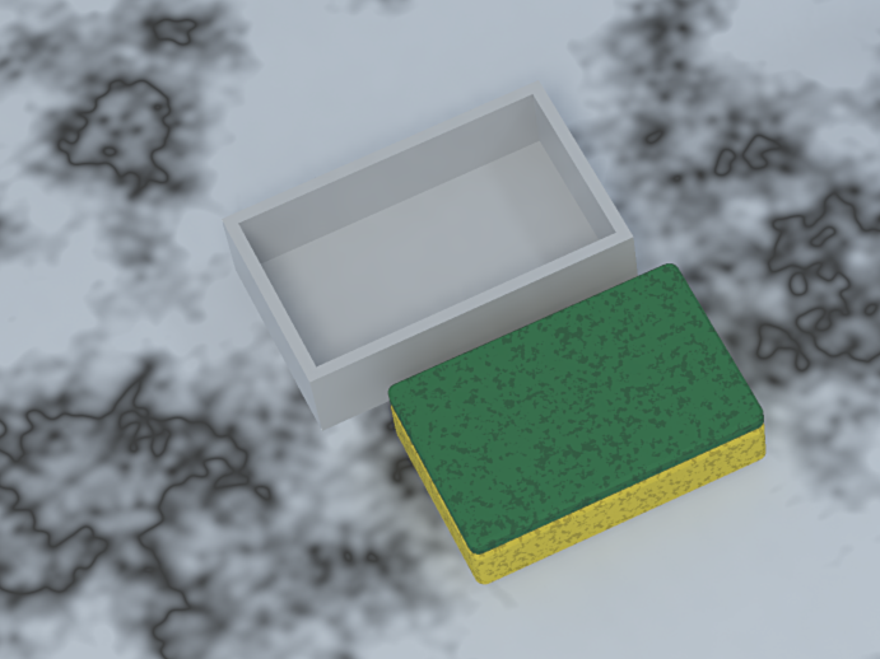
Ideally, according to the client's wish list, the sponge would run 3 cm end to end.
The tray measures 6 cm across.
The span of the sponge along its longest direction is 9 cm.
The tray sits 112 cm from the camera.
